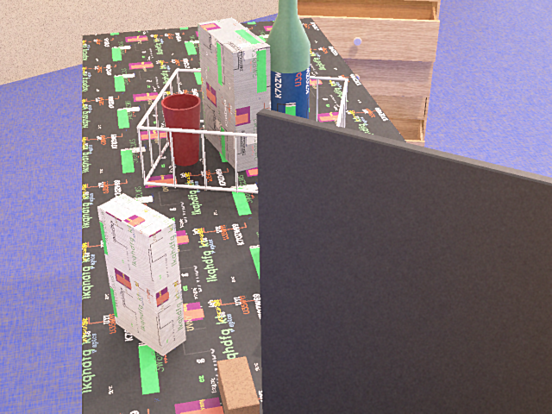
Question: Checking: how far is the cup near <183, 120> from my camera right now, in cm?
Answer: 123.6 centimeters

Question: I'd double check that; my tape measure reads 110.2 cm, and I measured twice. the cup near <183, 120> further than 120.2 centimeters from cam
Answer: Nope

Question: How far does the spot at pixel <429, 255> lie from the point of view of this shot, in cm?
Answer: 40.7 centimeters

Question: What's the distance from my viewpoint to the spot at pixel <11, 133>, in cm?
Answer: 307.1 centimeters

